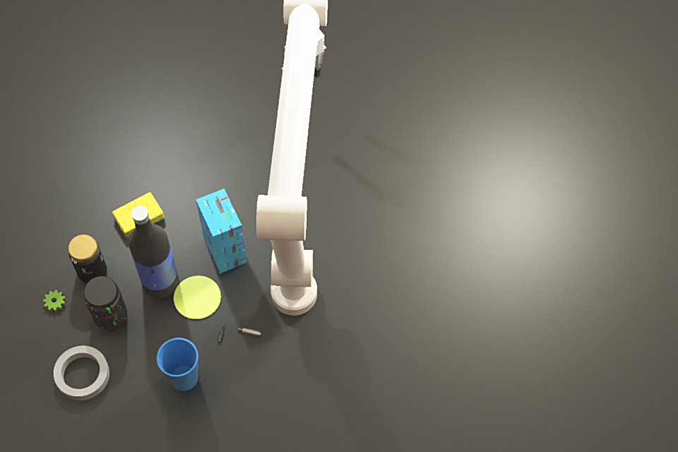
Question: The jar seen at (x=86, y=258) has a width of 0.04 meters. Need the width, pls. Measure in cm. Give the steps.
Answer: Physical span = 4.0 cm (your figure)
No estimate is needed, so the answer is 4.0 cm.
